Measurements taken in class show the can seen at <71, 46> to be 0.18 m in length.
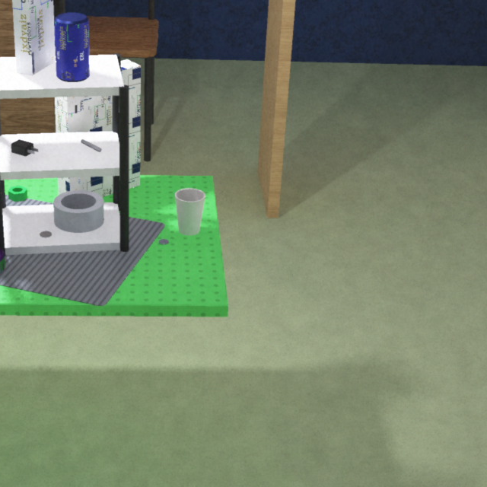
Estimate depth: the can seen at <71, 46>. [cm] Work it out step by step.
True size = 18.0 cm (as stated)
Endpoints: (71, 12), (72, 81)
Size in the image = sqrt((72 - 71)^2 + (81 - 12)^2) = 69 px
Focal length: about 1030 px
Distance from the camera = focal length * true size / size in the image = 1030 * 18.0 / 69 = 268.7 cm
